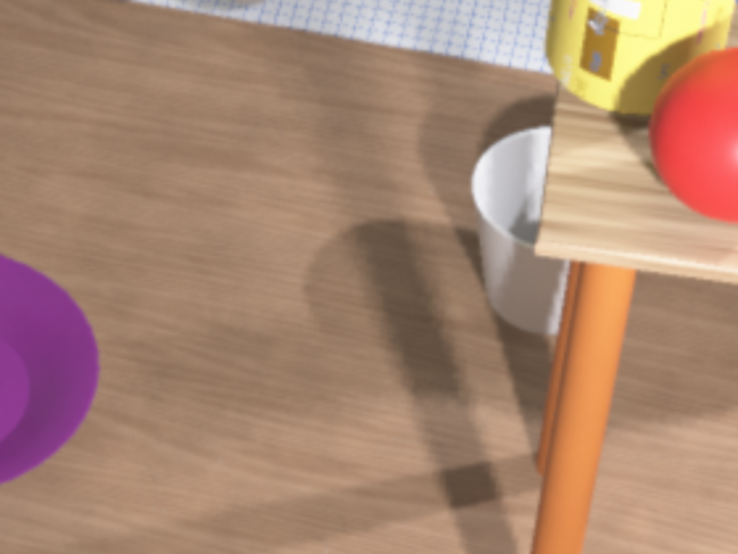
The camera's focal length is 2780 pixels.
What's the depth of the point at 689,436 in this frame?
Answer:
around 140.5 cm
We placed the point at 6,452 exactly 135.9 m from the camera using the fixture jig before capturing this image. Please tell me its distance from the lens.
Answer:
That 135.9 m doesn't fit this picture. I'd estimate 135.9 cm.
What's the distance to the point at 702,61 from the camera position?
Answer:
around 106 cm
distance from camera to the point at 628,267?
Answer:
around 107.5 cm
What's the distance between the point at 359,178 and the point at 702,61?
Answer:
around 47 cm
